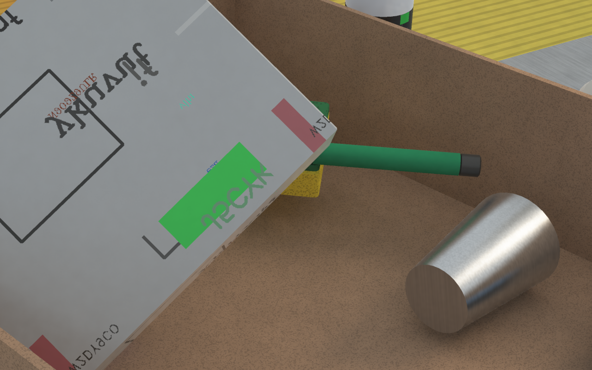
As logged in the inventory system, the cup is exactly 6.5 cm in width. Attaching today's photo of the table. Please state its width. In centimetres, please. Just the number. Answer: 6.5
